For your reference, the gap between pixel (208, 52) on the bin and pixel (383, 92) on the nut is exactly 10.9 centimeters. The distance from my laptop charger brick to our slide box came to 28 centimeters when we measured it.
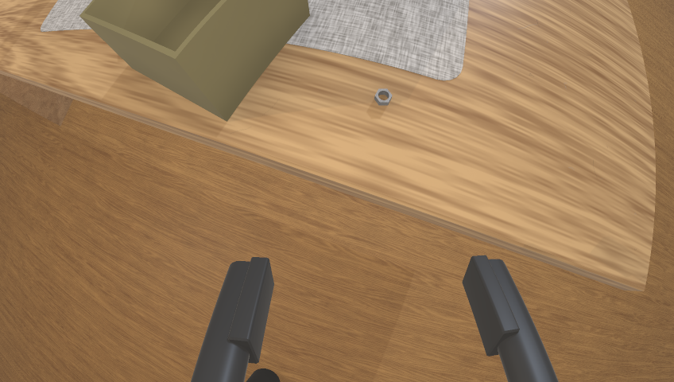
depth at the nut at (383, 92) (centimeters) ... 19.3
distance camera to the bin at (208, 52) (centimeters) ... 13.9
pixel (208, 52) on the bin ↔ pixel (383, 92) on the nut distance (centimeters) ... 10.9
